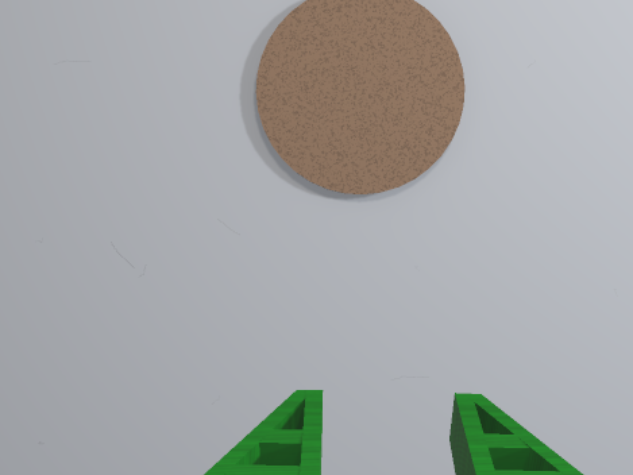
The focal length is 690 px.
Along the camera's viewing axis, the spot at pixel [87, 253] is 32.7 centimeters out.
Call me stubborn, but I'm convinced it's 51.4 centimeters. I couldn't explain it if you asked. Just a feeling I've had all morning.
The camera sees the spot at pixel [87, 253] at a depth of 32.7 centimeters.
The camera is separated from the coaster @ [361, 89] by 31.7 centimeters.
